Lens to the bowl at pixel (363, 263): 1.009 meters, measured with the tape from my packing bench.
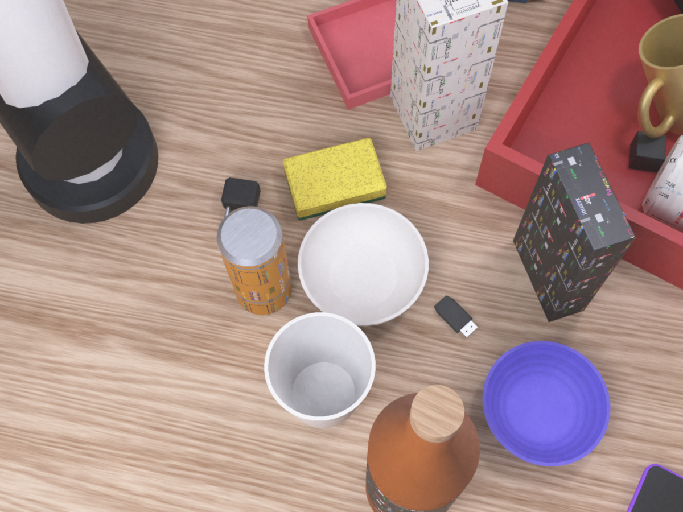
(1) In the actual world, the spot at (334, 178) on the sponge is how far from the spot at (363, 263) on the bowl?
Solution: Straight line: 0.099 meters.
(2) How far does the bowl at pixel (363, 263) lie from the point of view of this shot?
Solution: The camera is 1.009 meters from the bowl at pixel (363, 263).
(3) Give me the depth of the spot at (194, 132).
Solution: 1.078 meters from the camera.
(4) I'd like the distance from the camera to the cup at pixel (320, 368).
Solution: That's 0.966 meters.
